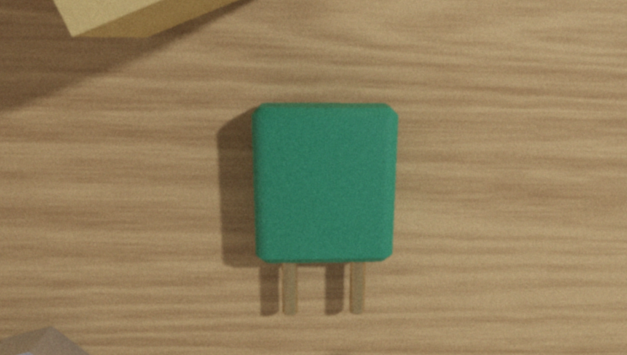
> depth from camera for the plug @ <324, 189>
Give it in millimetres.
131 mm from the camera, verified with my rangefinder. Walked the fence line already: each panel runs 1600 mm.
131 mm
